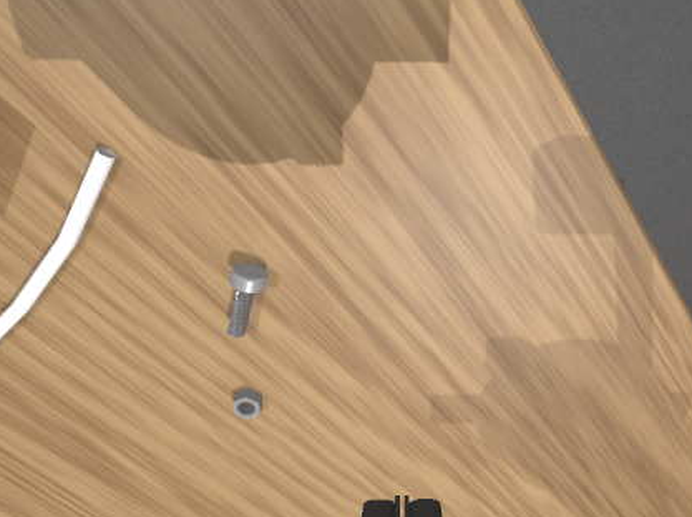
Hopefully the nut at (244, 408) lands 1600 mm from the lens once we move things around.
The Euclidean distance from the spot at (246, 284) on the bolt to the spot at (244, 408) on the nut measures 82 mm.
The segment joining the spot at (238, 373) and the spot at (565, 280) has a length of 165 mm.
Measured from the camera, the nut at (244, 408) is 270 mm away.
